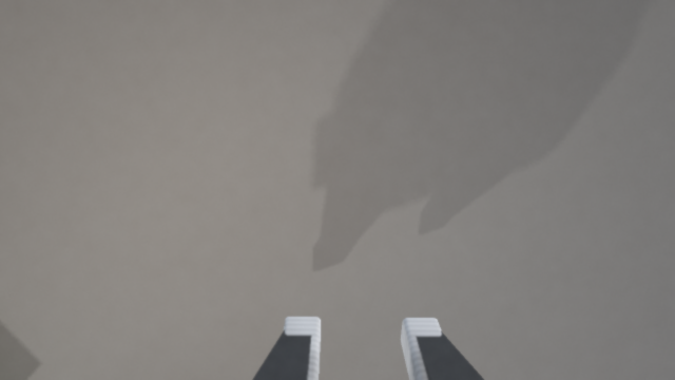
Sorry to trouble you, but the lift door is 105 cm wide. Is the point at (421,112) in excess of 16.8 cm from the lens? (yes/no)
No.
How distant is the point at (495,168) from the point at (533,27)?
5.9 cm.
